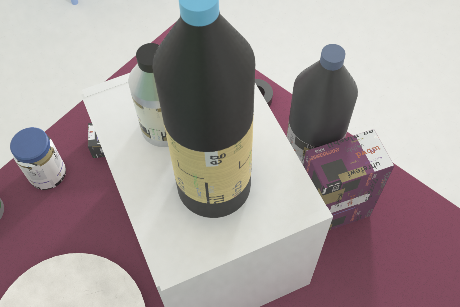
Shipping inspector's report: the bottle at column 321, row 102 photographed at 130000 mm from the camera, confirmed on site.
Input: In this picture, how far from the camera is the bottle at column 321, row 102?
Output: That 130000 mm doesn't fit this picture. I'd estimate 775 mm.
